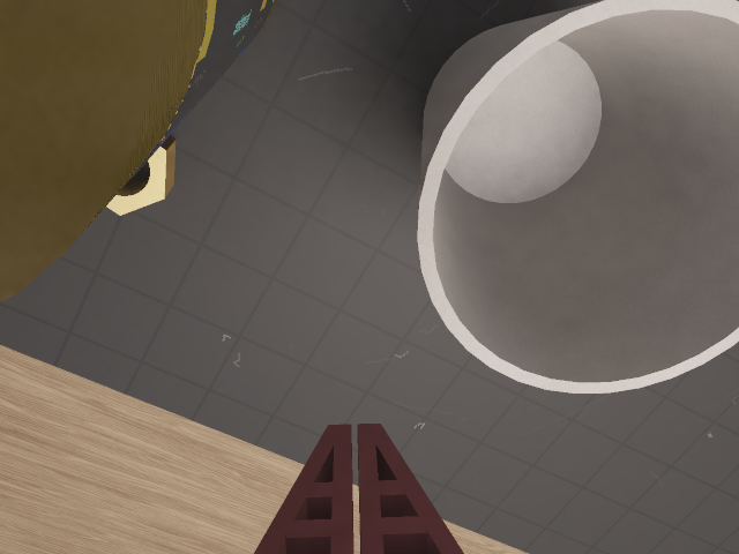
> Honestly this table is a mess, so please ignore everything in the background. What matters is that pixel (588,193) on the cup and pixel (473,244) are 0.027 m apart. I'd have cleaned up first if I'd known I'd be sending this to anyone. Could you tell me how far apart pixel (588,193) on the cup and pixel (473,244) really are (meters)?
0.027 m
